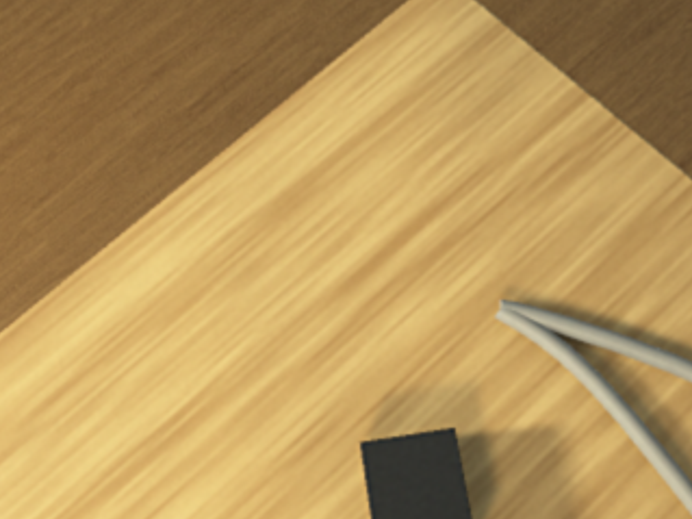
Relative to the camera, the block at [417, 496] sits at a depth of 9.6 inches.
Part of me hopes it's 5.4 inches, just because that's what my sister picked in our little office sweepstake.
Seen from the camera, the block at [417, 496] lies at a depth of 9.6 inches.
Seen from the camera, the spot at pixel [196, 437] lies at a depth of 10.6 inches.
